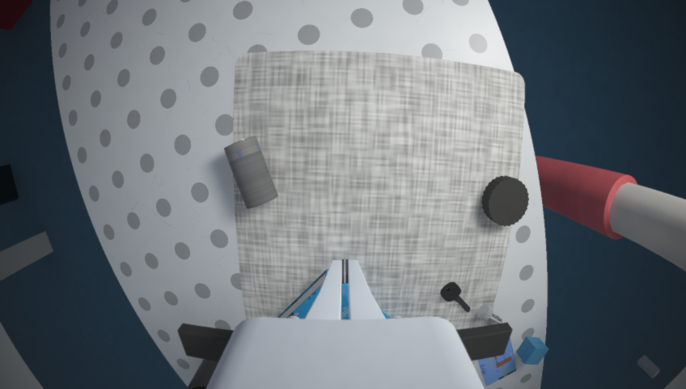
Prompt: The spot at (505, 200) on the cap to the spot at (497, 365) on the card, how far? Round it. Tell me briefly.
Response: Just about 26 cm.

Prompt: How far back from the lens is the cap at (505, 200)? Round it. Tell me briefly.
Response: Roughly 28 cm.

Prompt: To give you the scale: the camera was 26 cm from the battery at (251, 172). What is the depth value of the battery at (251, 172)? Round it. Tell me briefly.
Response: 26 cm, as you mentioned.

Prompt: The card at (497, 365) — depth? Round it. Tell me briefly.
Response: The camera is 35 cm from the card at (497, 365).

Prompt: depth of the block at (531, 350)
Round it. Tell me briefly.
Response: The camera is 32 cm from the block at (531, 350).

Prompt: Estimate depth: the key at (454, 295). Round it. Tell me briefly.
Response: 32 cm from the camera.

